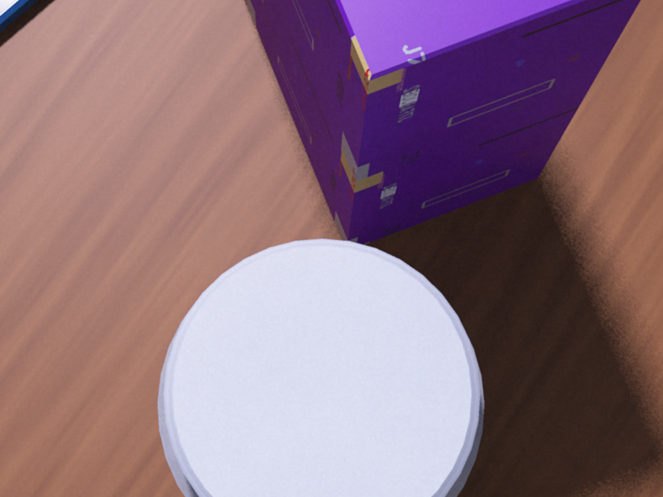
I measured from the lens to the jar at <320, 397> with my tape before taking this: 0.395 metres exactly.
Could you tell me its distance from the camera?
0.395 metres.
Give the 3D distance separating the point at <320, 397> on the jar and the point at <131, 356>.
0.17 metres.
